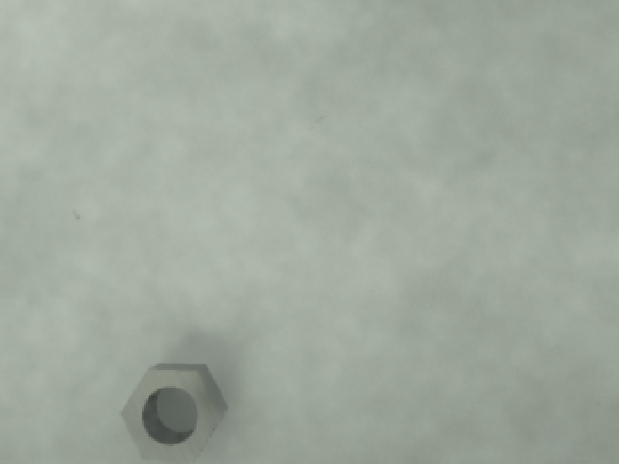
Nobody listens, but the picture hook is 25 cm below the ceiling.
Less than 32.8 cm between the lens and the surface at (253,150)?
Yes.
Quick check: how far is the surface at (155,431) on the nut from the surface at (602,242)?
About 22 cm.
